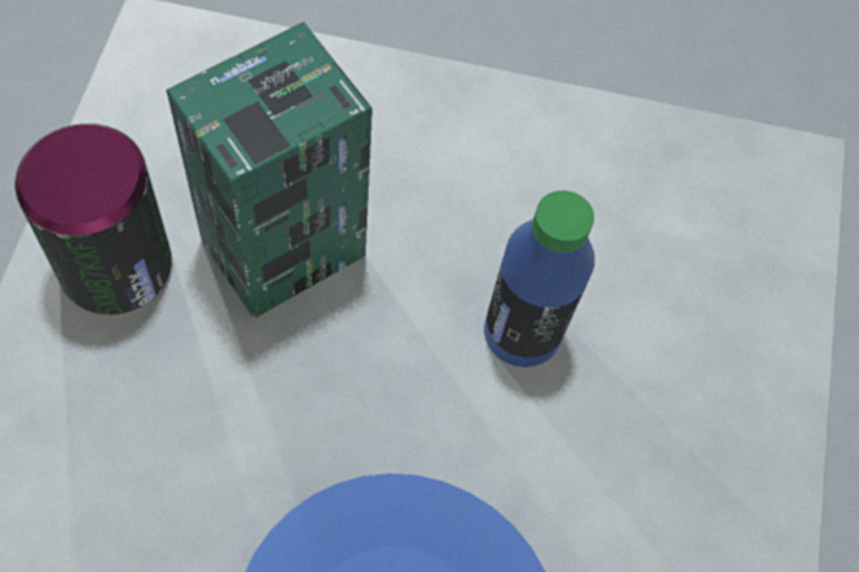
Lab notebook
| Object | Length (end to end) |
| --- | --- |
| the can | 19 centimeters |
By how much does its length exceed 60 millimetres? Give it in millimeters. 130 millimetres
